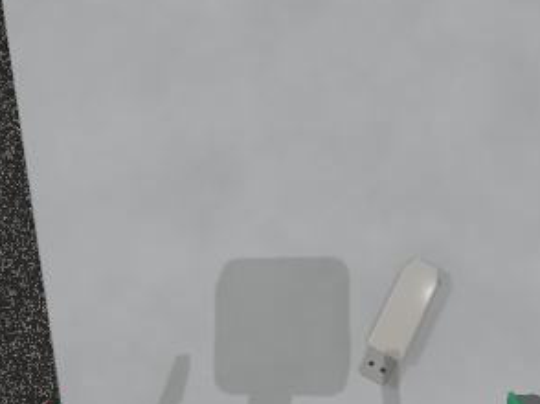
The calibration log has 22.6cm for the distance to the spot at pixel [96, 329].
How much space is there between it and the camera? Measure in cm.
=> 22.6cm.
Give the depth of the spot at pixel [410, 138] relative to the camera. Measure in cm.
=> 20.5cm.
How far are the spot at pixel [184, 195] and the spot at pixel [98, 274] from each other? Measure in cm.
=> 4cm.
